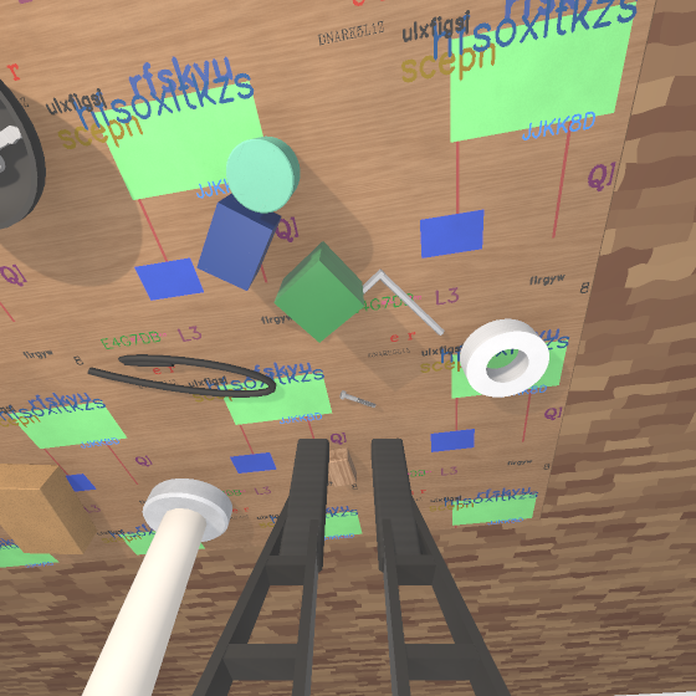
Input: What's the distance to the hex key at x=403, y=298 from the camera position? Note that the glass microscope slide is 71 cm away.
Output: Along the camera's viewing axis, the hex key at x=403, y=298 is 26 cm out.
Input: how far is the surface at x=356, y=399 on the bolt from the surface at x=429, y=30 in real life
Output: Taking depth into account, the surface at x=356, y=399 on the bolt and the surface at x=429, y=30 are 25 cm apart.
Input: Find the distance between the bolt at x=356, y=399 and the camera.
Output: The bolt at x=356, y=399 is at a depth of 31 cm.
